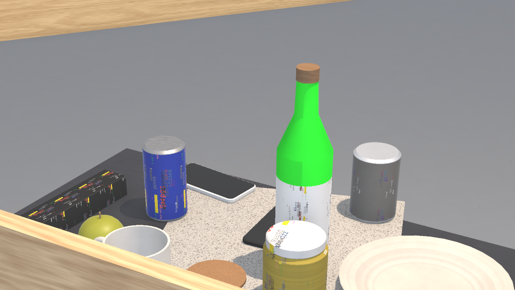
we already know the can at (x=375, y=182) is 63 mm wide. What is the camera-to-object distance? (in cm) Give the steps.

Real span = 6.3 cm (as stated)
Edge pixels: (351, 180), (397, 184)
Span in pixels = √((397 − 351)² + (184 − 180)²) = 46 px
Focal length ≈ 860 px
Distance from the camera = focal length × real span / span in pixels = 860 × 6.3 / 46 = 117.8 cm
